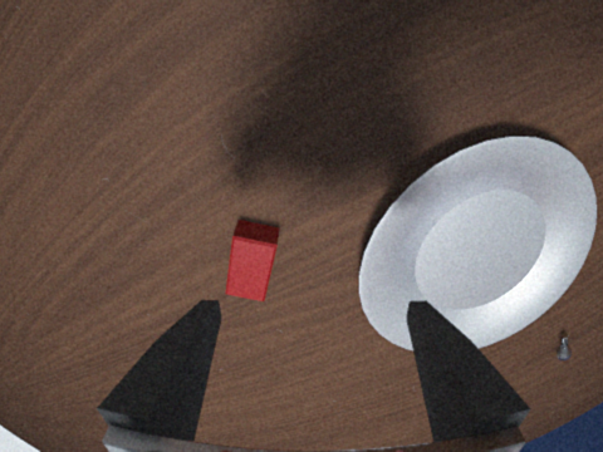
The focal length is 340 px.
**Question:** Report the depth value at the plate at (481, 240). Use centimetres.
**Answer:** 20.7

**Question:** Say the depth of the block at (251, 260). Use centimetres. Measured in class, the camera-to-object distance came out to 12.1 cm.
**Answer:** 12.1

